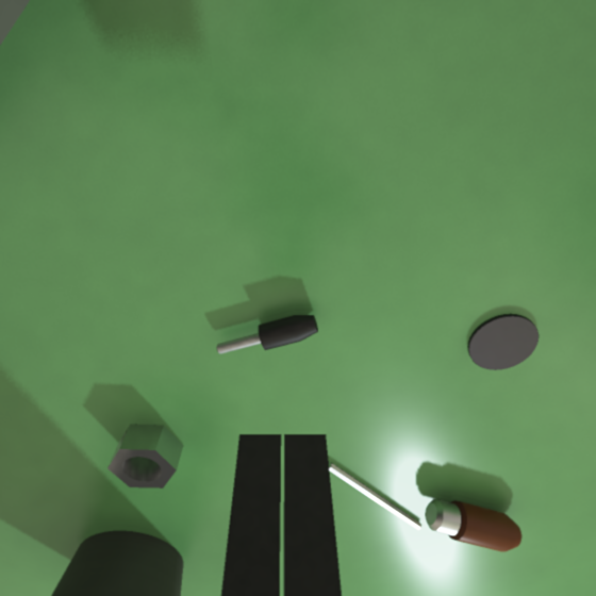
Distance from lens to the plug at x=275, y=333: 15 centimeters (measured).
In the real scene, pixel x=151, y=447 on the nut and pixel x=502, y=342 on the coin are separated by 14.4 centimeters, point to point.
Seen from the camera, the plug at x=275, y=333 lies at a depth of 15 centimeters.
